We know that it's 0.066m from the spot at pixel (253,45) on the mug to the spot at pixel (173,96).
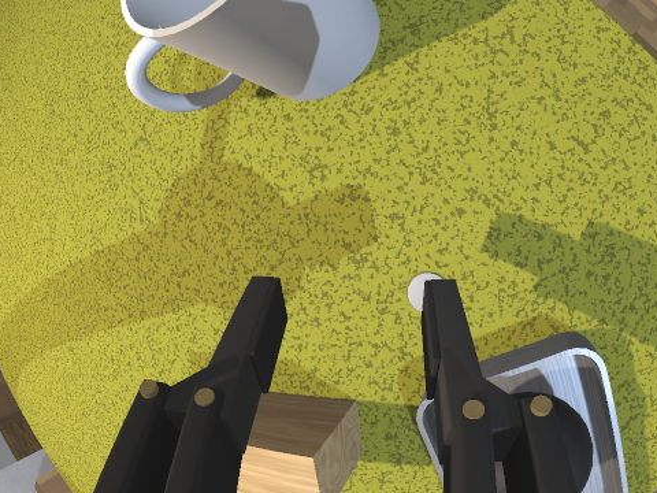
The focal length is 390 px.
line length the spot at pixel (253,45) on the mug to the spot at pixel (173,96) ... 0.066m
